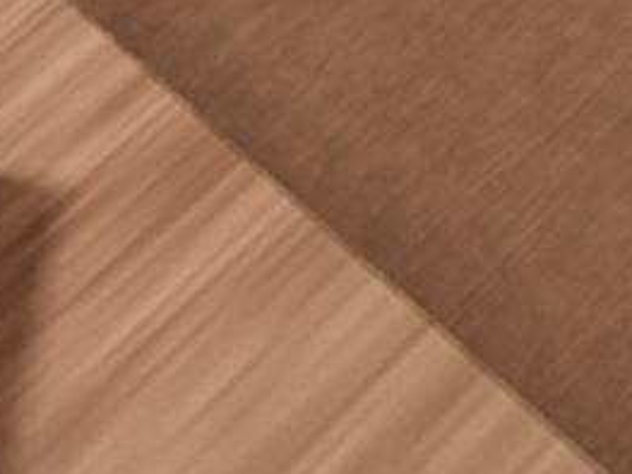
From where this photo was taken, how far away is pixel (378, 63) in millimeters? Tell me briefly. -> 1231 millimetres or so.
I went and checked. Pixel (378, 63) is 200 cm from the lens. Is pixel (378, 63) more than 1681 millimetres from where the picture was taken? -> yes
